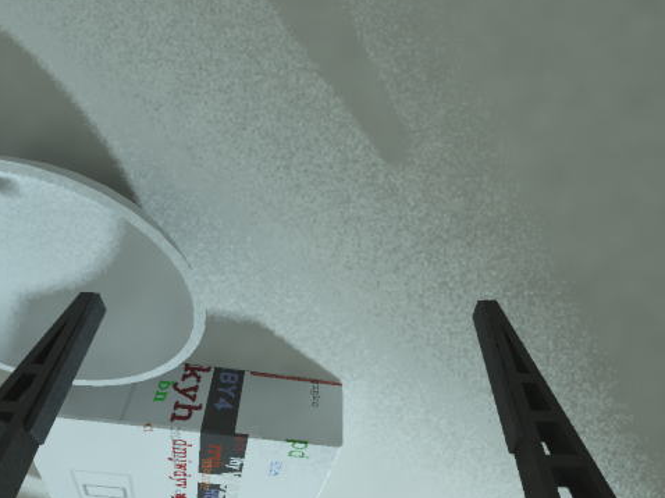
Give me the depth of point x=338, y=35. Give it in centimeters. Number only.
9.8
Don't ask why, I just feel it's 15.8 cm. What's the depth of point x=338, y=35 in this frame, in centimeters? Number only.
9.8
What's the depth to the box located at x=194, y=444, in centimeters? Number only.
16.3
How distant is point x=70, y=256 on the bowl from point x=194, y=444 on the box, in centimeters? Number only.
7.4
